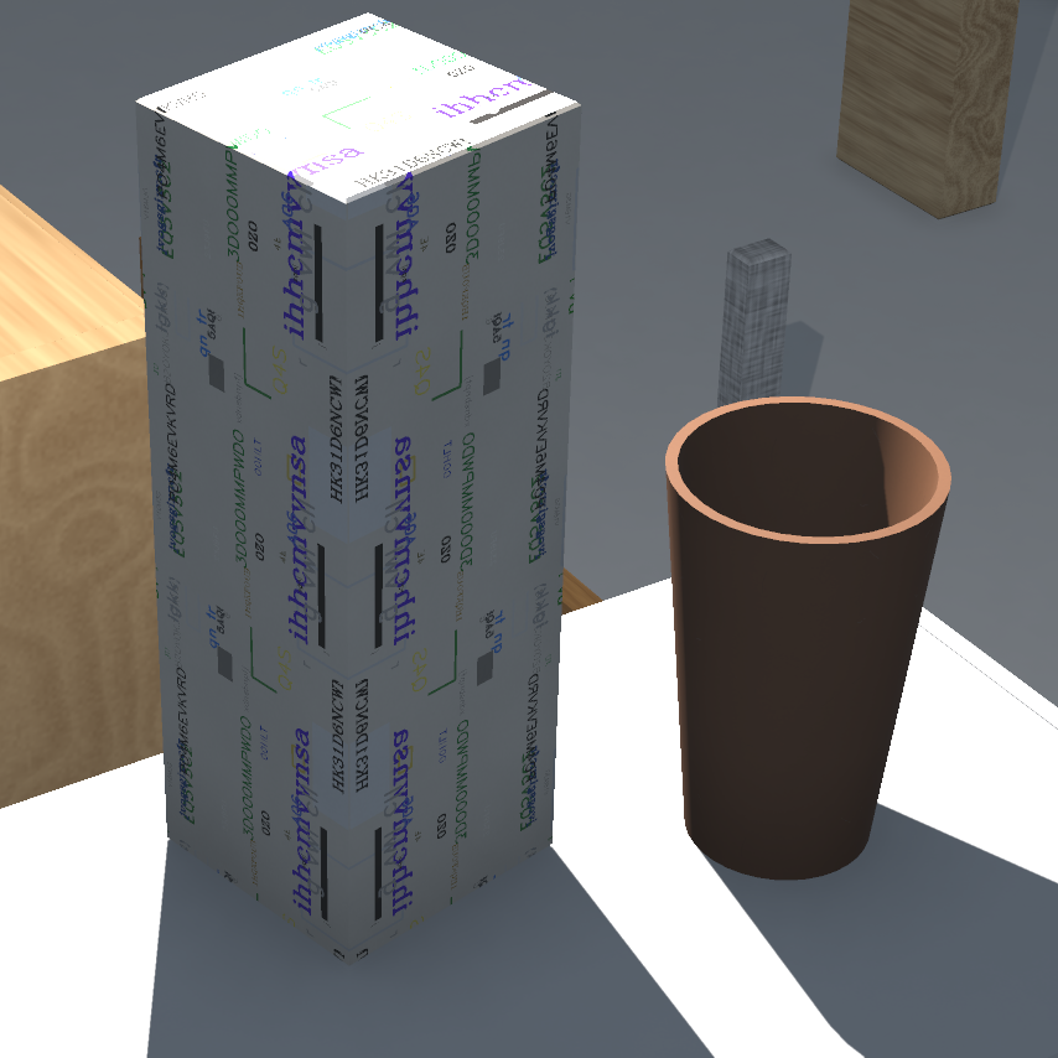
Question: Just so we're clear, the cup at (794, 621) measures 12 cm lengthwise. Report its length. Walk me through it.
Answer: Actual size ≈ 12.0 cm (given)
Answer: 12.0 cm
